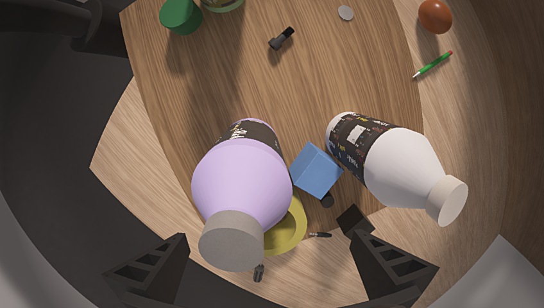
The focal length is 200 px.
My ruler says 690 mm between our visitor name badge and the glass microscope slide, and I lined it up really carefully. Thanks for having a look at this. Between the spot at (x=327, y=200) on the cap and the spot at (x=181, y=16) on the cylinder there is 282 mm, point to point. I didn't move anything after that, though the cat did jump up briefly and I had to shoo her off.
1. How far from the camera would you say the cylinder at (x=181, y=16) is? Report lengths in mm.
156 mm.
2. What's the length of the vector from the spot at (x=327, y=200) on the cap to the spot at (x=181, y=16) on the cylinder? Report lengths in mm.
282 mm.
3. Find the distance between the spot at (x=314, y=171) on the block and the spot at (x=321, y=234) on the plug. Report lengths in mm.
140 mm.
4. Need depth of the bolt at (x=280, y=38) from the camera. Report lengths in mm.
192 mm.
